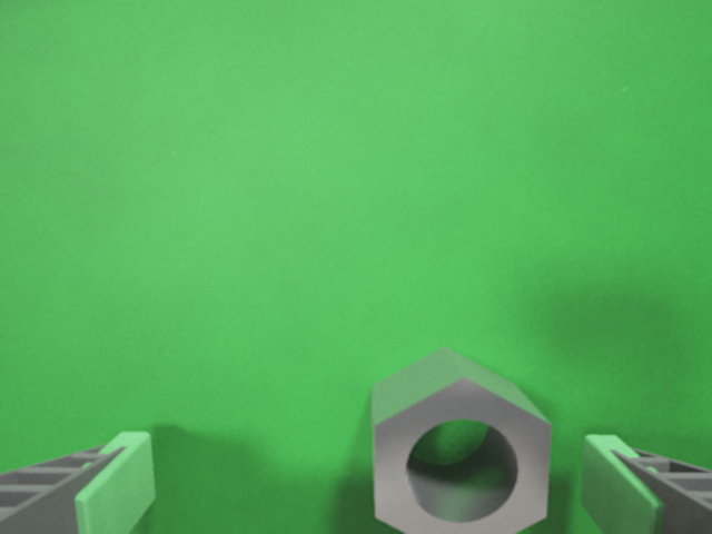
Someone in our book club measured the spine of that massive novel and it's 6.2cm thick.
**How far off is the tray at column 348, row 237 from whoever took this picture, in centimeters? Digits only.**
9.9

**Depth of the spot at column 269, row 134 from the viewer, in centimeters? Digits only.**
9.6

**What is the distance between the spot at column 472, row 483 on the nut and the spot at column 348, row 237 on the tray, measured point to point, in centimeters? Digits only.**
7

